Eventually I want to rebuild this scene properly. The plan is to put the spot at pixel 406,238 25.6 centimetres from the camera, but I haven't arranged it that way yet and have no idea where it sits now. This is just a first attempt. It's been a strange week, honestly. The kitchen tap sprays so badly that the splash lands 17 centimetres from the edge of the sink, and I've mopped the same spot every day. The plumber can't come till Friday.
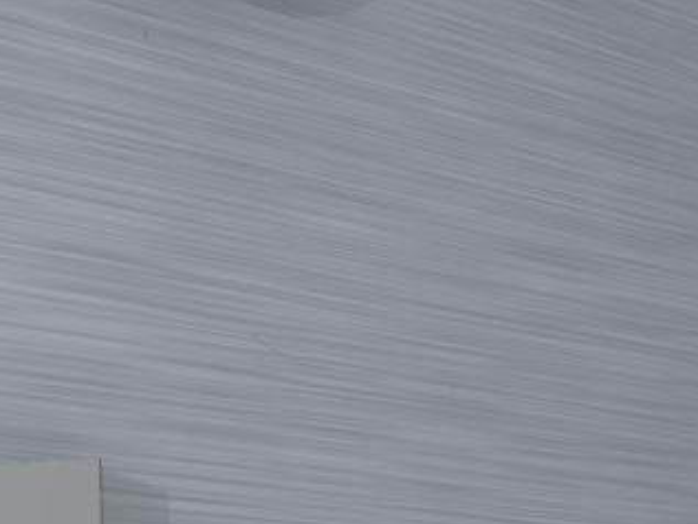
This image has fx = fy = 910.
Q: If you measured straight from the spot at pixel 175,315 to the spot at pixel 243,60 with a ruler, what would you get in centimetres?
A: 8.5 centimetres
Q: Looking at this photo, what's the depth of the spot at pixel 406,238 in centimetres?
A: 29 centimetres
